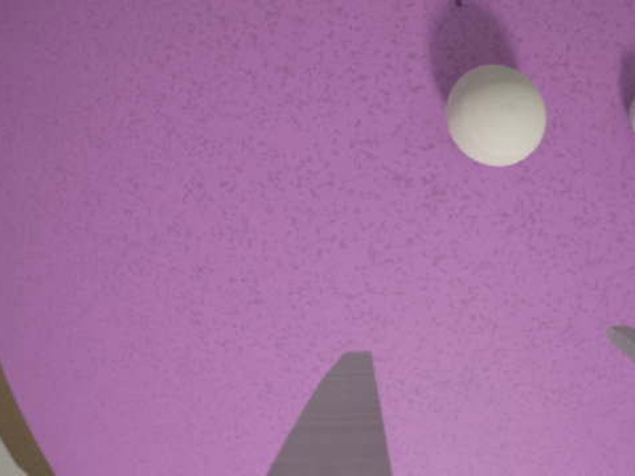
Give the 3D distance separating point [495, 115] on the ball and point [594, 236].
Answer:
The segment joining point [495, 115] on the ball and point [594, 236] has a length of 132 millimetres.
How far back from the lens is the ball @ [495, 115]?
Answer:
The depth of the ball @ [495, 115] is 151 millimetres.
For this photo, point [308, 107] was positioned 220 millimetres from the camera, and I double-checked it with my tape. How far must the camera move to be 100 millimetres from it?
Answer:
It works out to 120 millimetres.
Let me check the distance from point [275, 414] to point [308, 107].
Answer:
A straight line from point [275, 414] to point [308, 107] would be 254 millimetres long.
